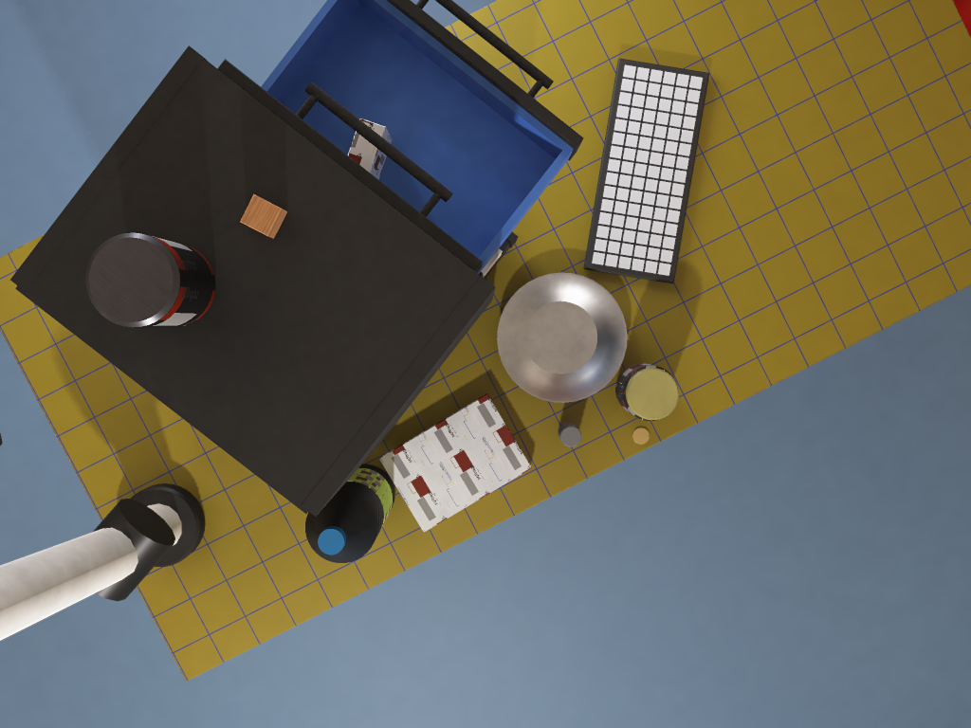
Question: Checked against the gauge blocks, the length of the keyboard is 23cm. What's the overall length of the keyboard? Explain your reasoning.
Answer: True size ≈ 23.0 cm (given)
There's nothing to calculate: the length is 23.0 cm.
